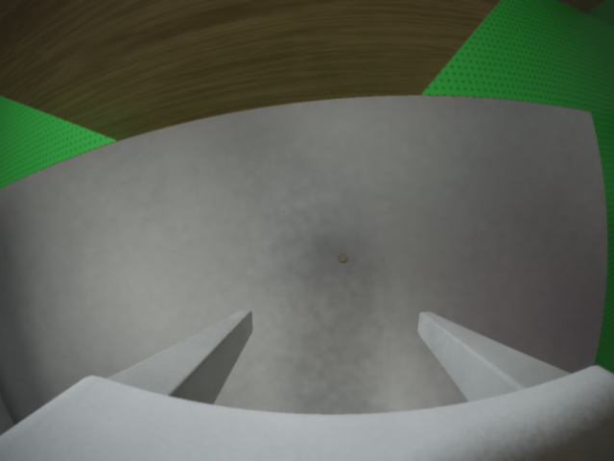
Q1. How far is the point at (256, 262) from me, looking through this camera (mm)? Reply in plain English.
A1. The distance from the camera to the point at (256, 262) is 310 millimetres.

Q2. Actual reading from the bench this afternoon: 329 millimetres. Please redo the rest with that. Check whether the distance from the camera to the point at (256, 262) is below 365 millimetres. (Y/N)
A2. Y

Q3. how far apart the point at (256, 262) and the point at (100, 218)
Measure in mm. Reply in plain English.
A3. Measured point to point, the point at (256, 262) and the point at (100, 218) are 236 millimetres apart.

